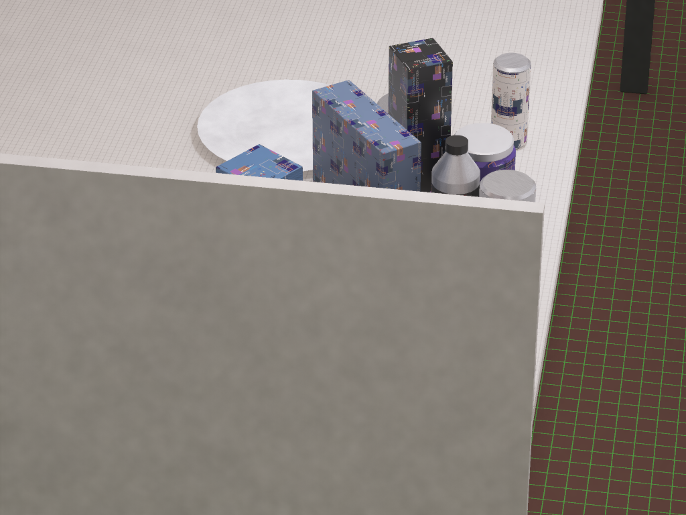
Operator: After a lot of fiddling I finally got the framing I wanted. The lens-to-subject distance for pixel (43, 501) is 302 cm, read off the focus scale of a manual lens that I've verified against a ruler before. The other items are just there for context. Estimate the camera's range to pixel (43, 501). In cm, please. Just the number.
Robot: 302
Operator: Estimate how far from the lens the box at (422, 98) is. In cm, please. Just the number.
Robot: 334
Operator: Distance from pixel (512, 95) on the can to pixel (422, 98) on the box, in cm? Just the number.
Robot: 20
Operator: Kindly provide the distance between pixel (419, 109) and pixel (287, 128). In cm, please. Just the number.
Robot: 31
